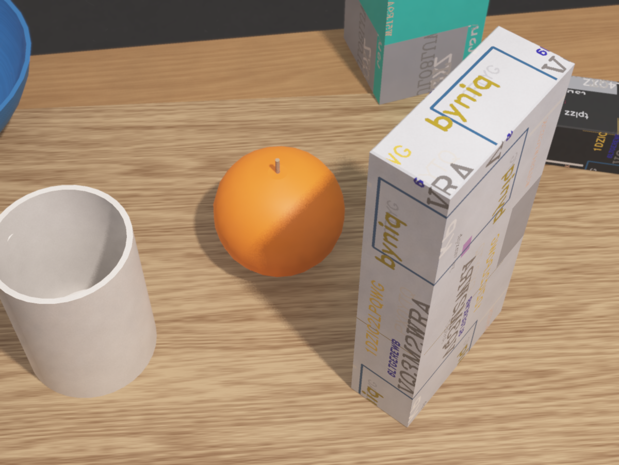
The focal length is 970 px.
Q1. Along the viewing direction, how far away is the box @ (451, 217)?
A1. approximately 0.38 m

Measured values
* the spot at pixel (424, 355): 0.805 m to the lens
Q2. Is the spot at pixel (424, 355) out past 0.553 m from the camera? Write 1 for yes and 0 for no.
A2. 1

